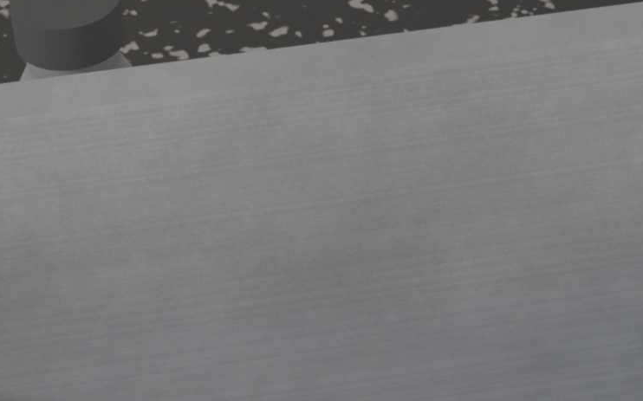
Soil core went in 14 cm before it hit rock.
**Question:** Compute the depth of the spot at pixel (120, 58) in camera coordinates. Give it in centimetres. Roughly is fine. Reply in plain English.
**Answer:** Somewhere near 45 cm.

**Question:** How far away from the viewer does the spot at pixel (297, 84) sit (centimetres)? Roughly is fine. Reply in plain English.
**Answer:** 36 cm from the camera.

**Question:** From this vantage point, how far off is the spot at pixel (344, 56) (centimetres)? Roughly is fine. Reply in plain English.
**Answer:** Maybe 37 cm.

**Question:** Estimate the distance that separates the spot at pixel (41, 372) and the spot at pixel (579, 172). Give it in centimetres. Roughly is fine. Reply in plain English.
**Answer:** About 14 cm, straight-line.

